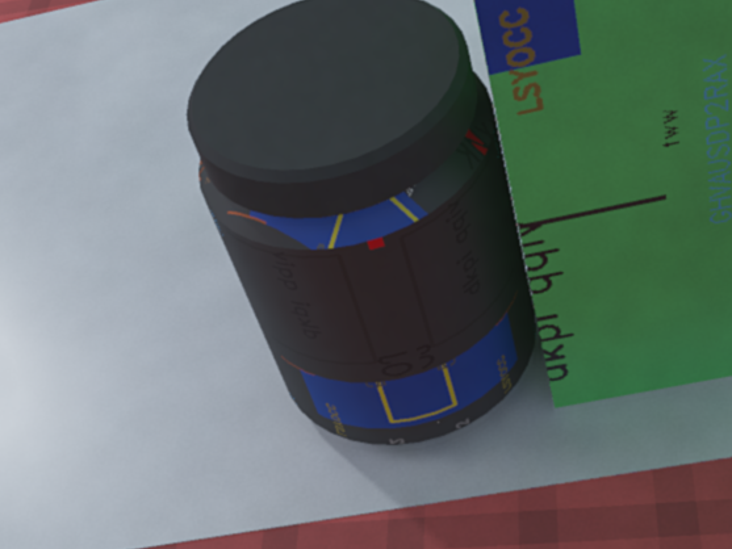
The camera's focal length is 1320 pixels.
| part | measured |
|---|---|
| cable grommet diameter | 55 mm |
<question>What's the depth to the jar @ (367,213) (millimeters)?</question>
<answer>293 mm</answer>
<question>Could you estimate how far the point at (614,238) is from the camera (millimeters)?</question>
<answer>307 mm</answer>
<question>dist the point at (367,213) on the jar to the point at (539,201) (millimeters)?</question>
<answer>39 mm</answer>
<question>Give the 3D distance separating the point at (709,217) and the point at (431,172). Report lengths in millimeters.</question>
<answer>65 mm</answer>
